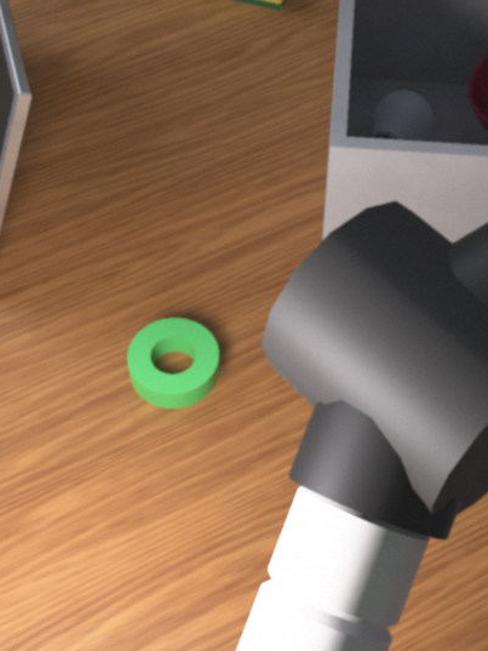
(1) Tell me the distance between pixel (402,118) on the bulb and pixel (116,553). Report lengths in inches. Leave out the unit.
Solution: 16
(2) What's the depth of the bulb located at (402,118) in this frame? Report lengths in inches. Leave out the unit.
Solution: 33.7
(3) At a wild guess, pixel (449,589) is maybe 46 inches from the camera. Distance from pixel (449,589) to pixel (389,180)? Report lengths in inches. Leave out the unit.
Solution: 10.2
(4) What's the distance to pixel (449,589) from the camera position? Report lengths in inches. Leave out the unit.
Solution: 26.6
